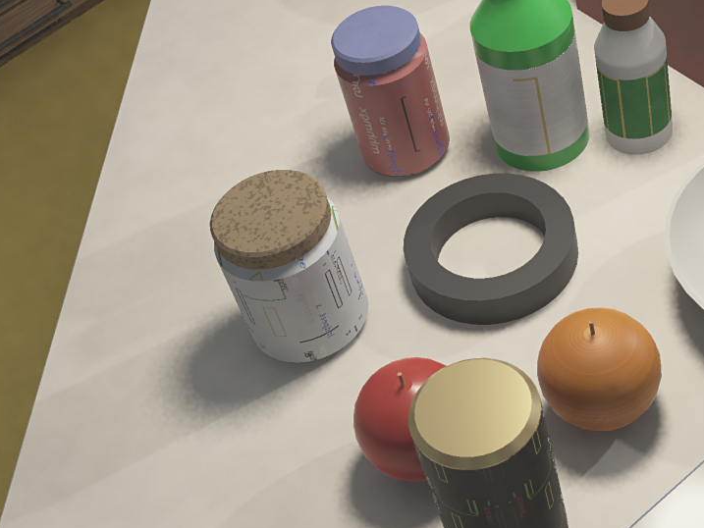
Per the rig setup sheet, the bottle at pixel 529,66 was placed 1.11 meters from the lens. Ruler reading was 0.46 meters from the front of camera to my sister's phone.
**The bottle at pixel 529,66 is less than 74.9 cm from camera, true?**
No

